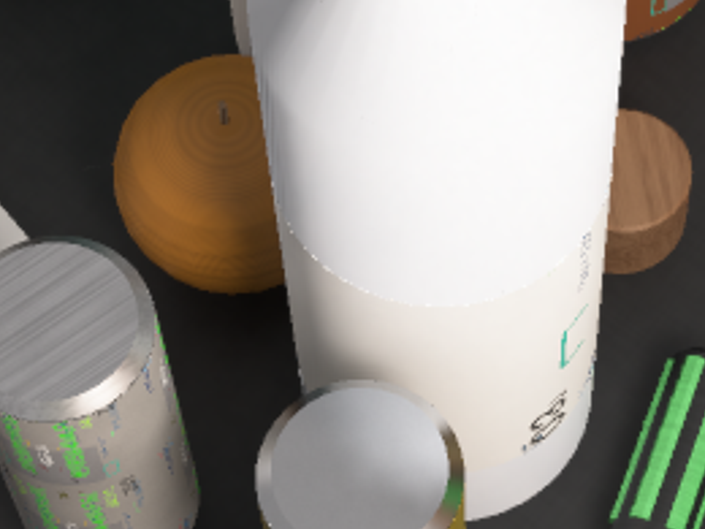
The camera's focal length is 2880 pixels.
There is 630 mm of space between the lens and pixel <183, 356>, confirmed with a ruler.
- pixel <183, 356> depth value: 630 mm.
